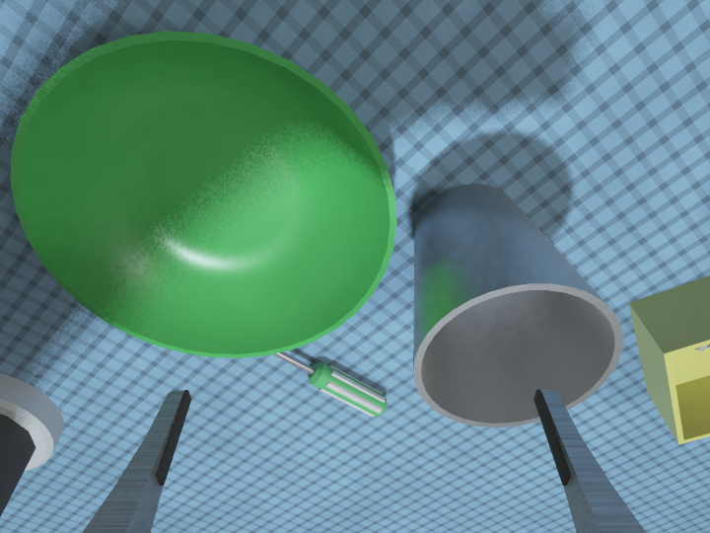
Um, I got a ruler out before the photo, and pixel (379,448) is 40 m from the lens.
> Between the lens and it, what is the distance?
40 m can't be right. It looks like about 39.6 cm.
